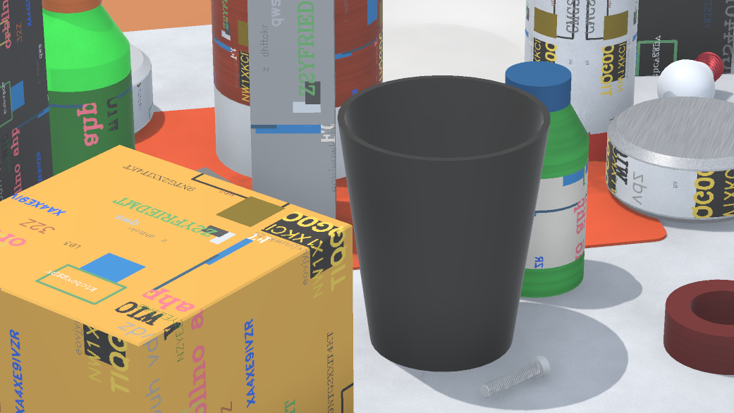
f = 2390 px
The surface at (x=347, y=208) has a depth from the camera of 1.196 meters.
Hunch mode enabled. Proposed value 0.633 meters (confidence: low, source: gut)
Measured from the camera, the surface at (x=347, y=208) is 1.196 meters away.
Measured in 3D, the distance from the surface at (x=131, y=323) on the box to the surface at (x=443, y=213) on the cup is 0.164 meters.
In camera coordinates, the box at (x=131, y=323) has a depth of 0.903 meters.
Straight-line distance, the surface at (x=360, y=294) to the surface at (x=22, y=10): 0.21 meters.
